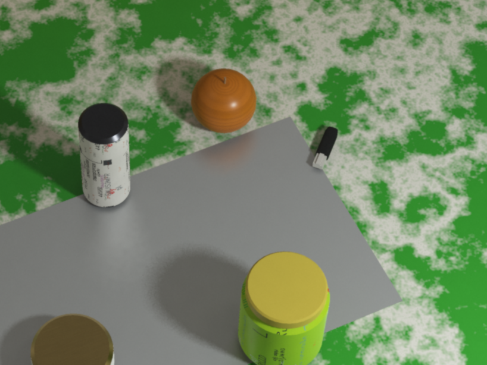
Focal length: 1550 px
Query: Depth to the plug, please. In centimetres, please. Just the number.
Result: 174
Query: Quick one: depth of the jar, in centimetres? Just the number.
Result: 152
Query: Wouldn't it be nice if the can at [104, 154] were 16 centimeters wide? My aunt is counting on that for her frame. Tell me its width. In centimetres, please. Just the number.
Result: 5
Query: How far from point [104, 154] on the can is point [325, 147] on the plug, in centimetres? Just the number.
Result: 27
